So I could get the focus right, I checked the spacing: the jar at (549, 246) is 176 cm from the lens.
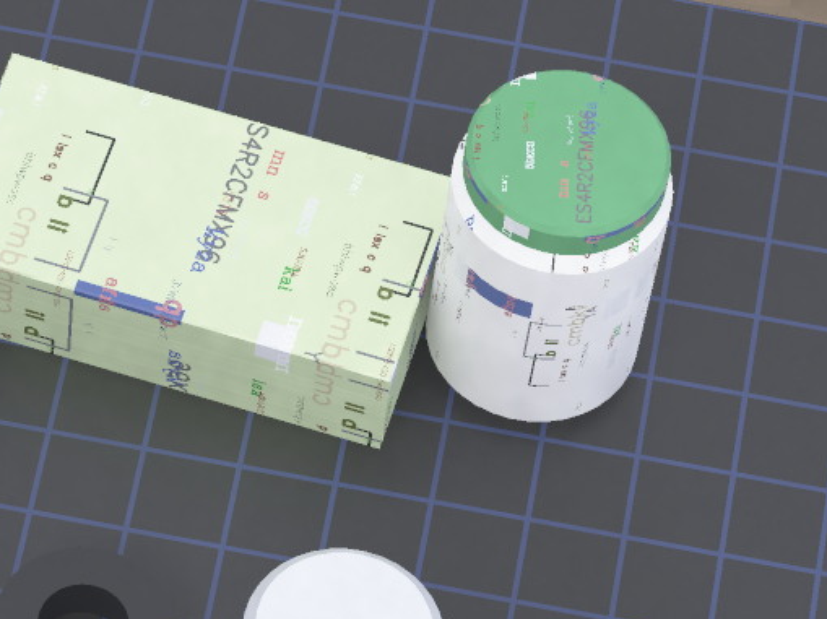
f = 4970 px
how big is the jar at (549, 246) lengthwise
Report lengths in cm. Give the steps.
Distance from the camera = 176.0 cm (as stated)
Endpoints: (522, 420), (581, 72)
Apparent span = √((581 - 522)² + (420 - 72)²) = 353 px
Actual span = distance from the camera · apparent span / focal length = 176.0 · 353 / 4970 = 12.5 cm
